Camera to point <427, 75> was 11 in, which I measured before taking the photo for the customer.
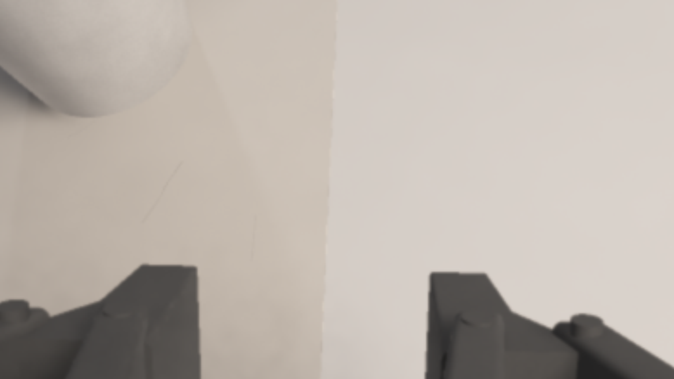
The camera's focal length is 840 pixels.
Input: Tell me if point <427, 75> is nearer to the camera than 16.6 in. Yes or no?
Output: yes
